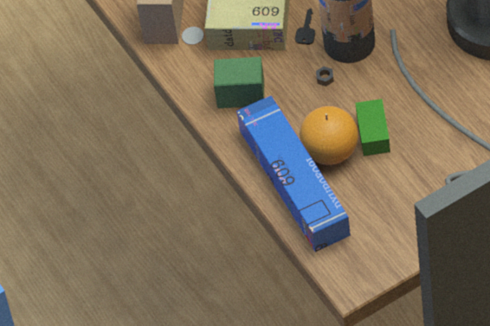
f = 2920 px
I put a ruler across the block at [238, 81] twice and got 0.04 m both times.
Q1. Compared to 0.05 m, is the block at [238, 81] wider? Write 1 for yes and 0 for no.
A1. 0

